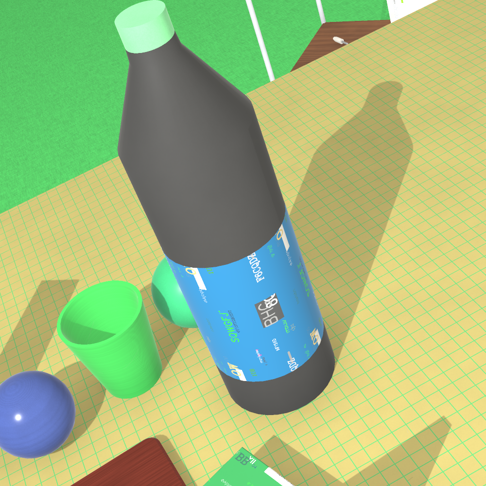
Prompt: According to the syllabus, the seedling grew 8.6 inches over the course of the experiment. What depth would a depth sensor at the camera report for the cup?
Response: About 25.9 inches.

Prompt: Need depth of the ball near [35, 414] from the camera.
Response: About 25.1 inches.

